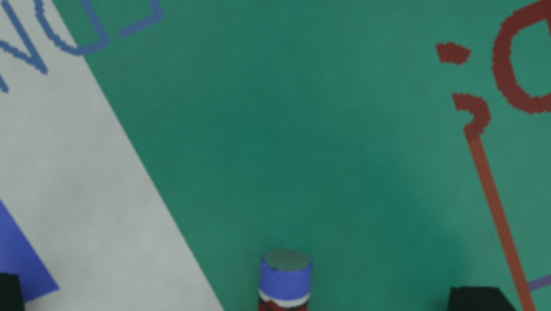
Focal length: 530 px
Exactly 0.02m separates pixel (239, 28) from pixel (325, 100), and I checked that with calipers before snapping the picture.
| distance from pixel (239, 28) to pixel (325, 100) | 0.02m |
